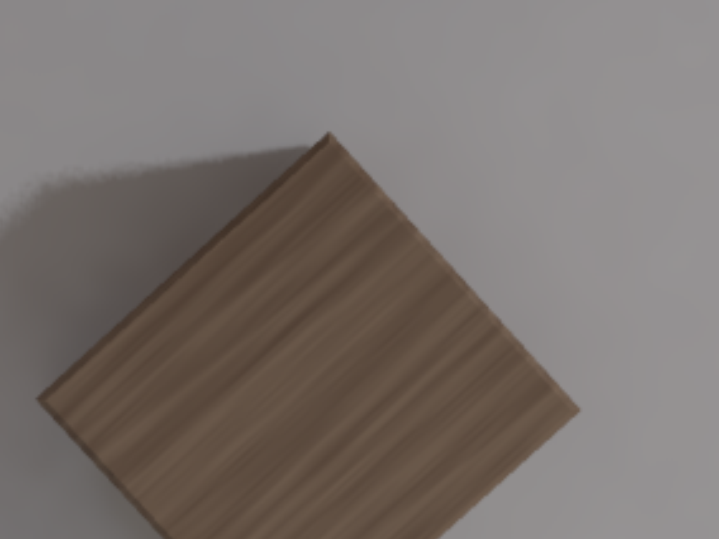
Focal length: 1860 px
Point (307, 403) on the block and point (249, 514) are 14 mm apart.
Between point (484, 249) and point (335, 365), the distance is 34 mm.
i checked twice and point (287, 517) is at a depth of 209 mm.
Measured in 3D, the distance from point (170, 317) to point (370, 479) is 29 mm.
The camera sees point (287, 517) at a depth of 209 mm.
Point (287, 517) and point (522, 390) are 30 mm apart.
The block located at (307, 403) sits 209 mm from the camera.
